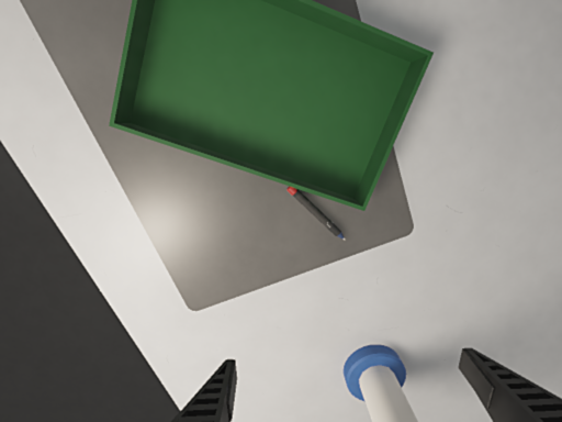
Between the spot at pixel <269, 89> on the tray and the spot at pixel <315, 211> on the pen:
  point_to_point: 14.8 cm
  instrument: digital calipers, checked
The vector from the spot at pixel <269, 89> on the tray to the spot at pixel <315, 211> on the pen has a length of 14.8 cm.
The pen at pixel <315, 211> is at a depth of 36.4 cm.
